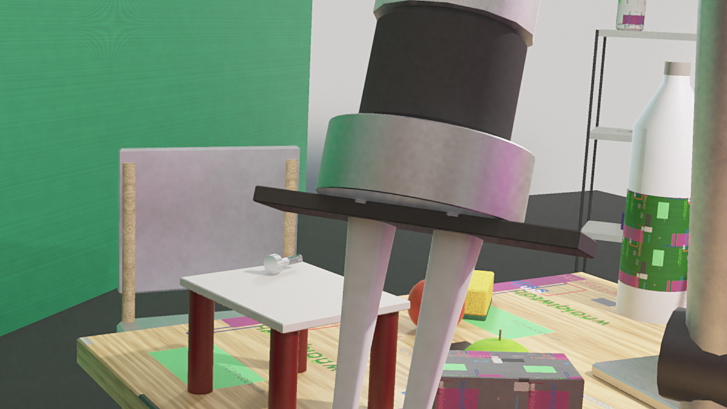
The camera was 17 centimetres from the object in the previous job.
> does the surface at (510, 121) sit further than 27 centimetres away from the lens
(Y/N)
Y
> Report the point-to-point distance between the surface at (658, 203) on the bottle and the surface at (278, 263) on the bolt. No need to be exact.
Roughly 50 centimetres in a straight line.
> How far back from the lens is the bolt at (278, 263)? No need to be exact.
I'd estimate 97 centimetres.
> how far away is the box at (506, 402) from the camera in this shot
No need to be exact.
Its depth is about 82 centimetres.
